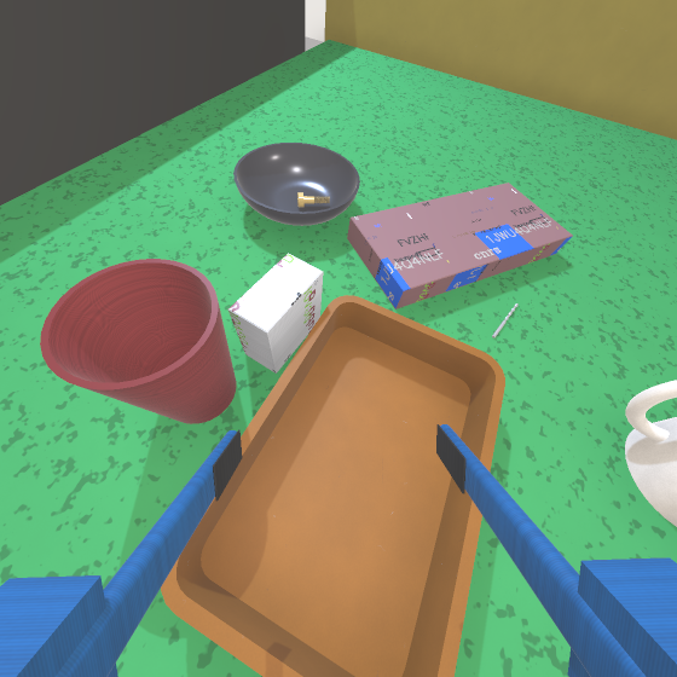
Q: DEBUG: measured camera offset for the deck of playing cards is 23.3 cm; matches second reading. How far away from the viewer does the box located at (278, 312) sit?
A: 18.4 cm, roughly.
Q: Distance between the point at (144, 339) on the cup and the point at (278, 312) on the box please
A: Roughly 8.7 cm in a straight line.
